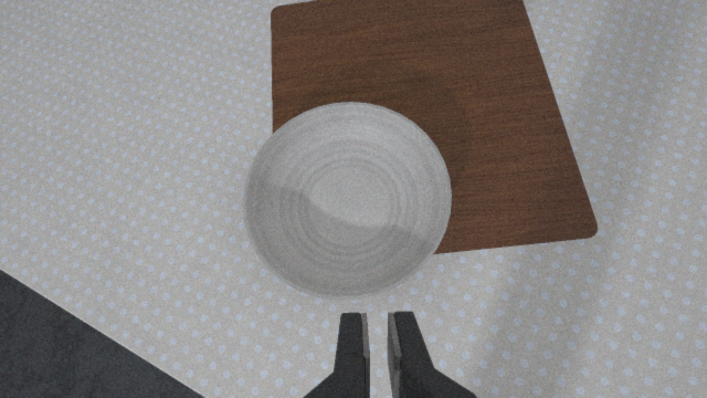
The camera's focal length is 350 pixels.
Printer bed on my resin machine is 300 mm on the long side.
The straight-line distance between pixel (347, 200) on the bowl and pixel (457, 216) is 111 mm.
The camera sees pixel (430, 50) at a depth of 410 mm.
